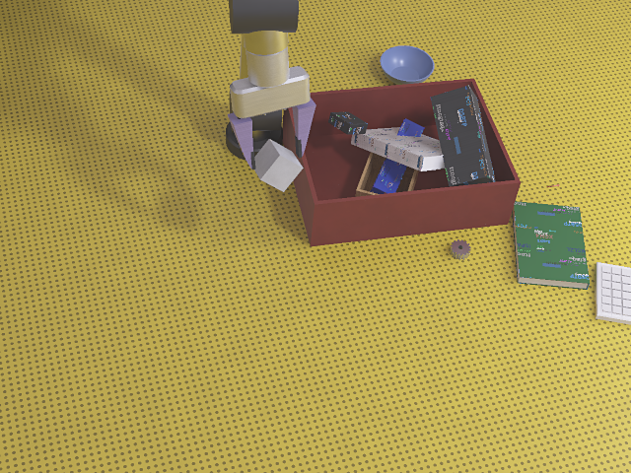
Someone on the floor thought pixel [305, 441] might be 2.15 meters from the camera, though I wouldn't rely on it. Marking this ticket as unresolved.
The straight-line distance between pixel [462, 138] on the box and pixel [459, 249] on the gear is 0.21 meters.
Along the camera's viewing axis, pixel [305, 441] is 1.77 meters out.
